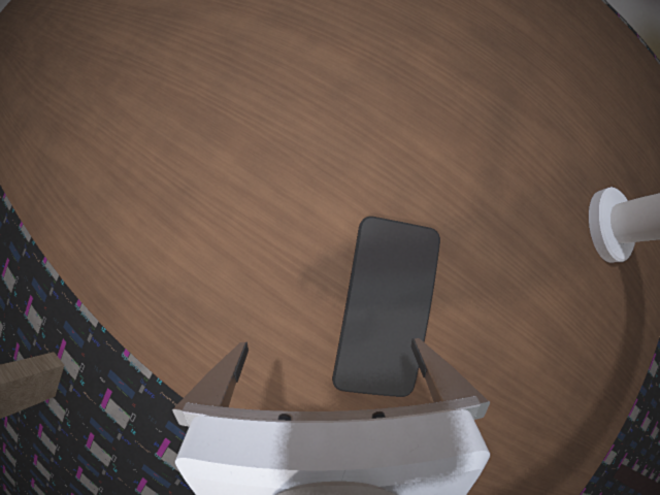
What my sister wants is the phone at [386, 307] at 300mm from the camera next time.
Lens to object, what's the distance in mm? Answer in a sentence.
The phone at [386, 307] has a depth from the camera of 230mm.

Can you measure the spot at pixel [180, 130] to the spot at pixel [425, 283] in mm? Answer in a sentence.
Measured point to point, the spot at pixel [180, 130] and the spot at pixel [425, 283] are 260mm apart.

